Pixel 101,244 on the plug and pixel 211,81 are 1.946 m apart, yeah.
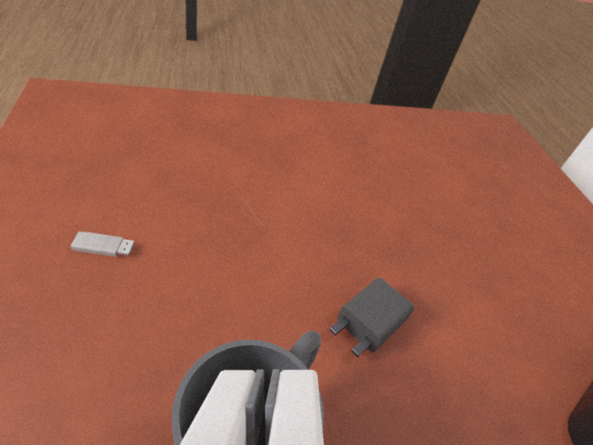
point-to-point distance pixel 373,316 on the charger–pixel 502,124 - 0.435 m
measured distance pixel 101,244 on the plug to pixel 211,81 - 1.946 m
